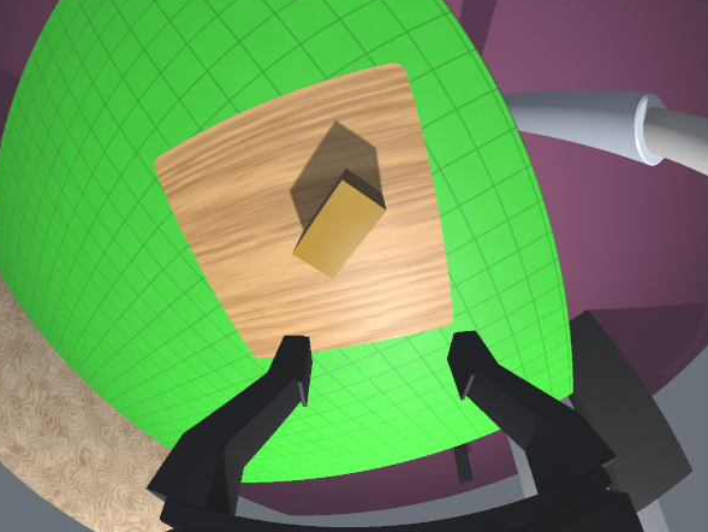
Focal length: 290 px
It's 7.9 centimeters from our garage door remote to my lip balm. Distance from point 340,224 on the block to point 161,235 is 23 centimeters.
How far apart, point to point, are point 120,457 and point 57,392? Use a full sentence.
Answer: Taking depth into account, point 120,457 and point 57,392 are 25.3 centimeters apart.
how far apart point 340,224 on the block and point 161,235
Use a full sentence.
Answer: The vector from point 340,224 on the block to point 161,235 has a length of 23 centimeters.
